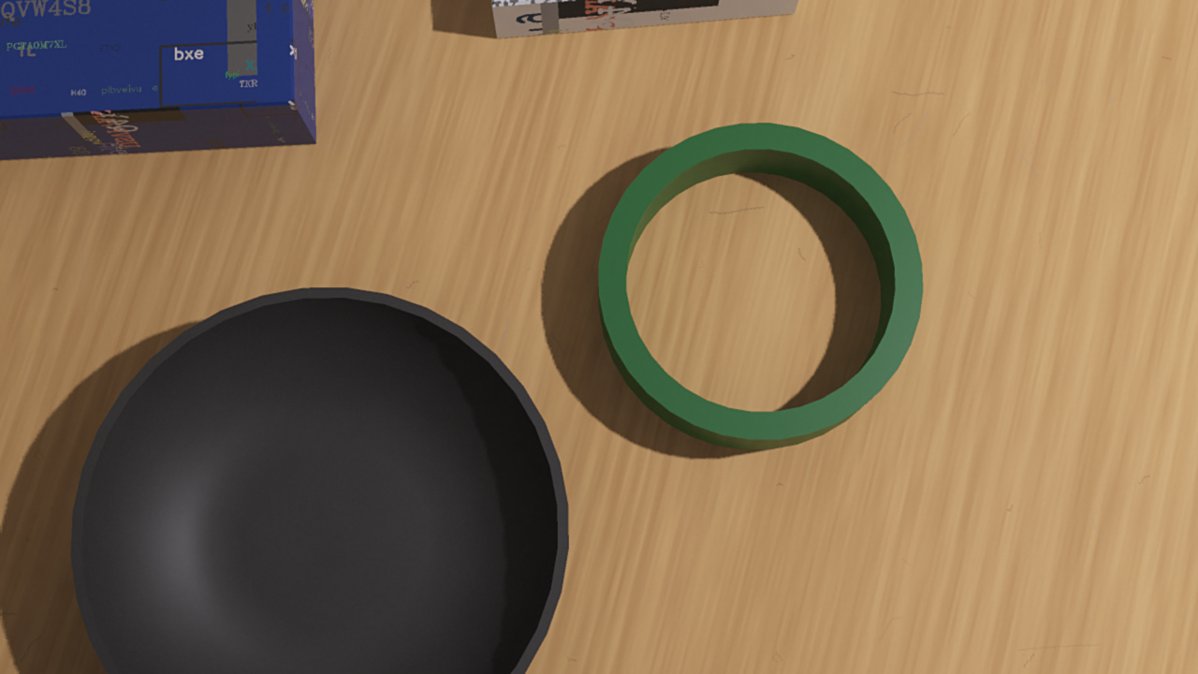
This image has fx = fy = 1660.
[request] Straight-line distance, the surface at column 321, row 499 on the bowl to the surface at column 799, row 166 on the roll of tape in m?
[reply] Roughly 0.169 m.
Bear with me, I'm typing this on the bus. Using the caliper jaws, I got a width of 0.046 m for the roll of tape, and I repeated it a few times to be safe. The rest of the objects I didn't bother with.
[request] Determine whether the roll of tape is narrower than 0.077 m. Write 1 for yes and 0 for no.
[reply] 1
